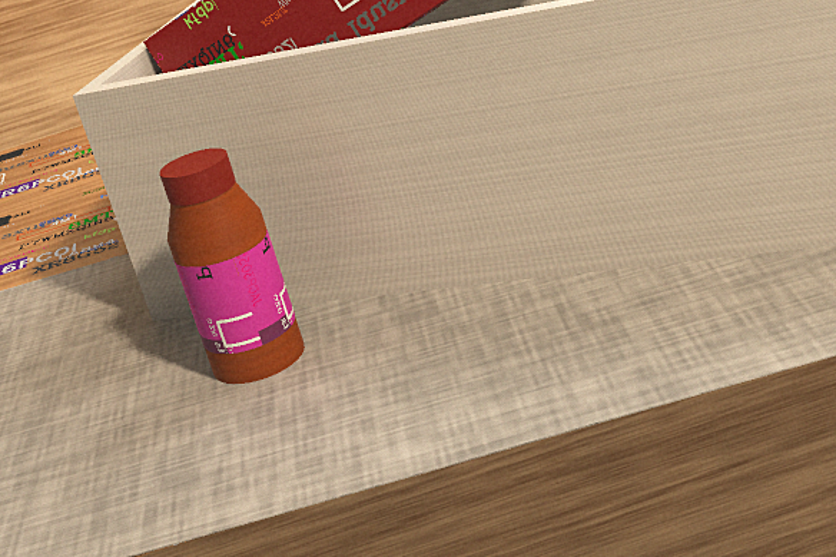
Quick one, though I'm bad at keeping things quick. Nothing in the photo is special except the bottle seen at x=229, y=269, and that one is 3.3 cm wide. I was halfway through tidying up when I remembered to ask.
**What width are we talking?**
3.3 cm.

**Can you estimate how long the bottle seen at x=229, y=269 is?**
8.4 cm.

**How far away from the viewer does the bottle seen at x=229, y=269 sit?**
53.9 cm.

